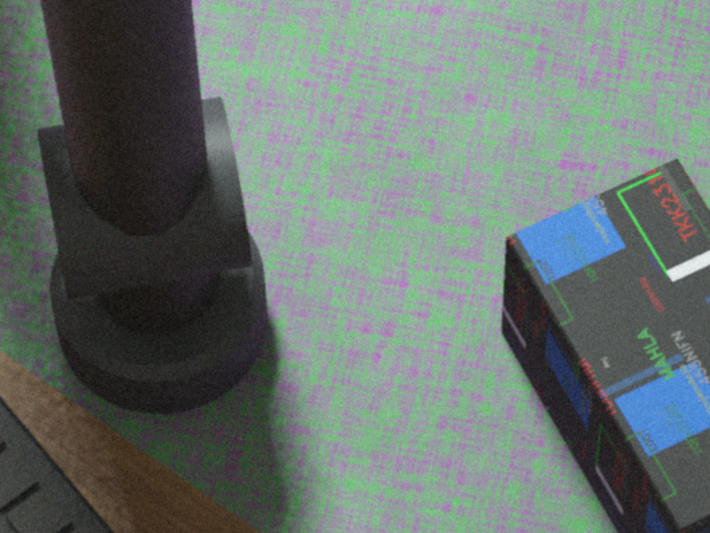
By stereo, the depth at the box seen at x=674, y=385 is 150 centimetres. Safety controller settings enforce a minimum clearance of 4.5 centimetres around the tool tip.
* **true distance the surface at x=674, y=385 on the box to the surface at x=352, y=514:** 17.2 centimetres
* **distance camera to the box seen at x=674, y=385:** 150 centimetres
